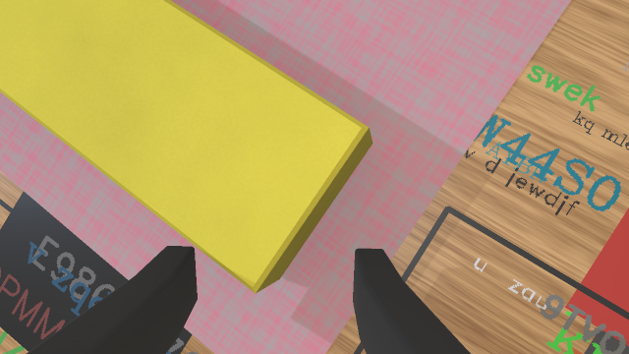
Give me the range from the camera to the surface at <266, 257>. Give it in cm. Approx. 11.5 cm.
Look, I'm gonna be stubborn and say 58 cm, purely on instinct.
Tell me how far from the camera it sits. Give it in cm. Approx. 11.5 cm.
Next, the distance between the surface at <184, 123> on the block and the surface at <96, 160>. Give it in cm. Approx. 3.1 cm.
